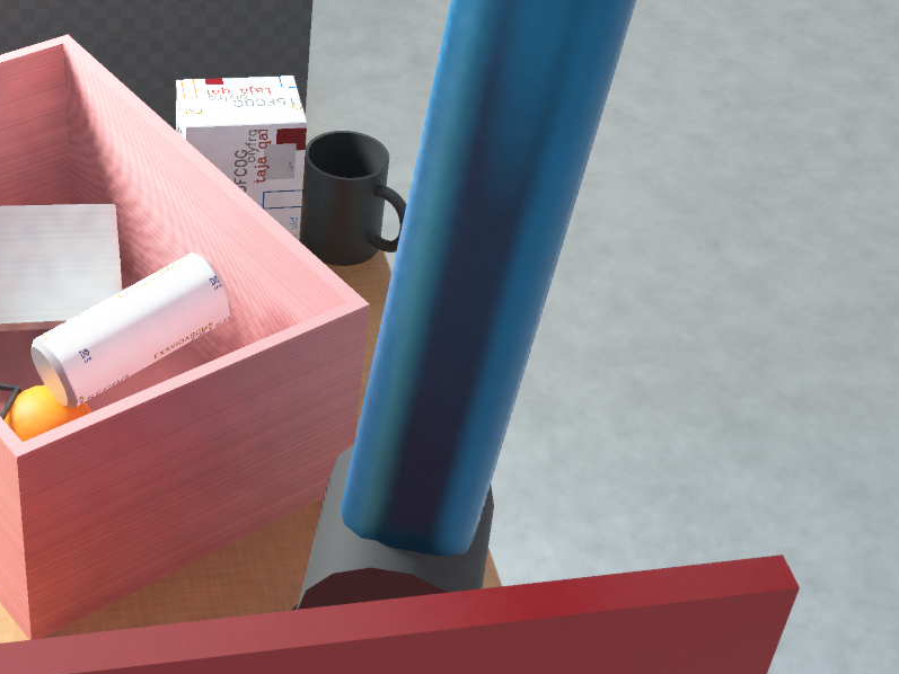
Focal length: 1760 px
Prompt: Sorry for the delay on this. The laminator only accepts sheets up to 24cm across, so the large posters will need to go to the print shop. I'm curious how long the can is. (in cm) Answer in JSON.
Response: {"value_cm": 13.9}

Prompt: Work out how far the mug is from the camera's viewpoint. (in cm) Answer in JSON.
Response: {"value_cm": 140.4}

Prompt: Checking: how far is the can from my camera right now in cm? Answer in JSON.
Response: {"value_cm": 117.6}

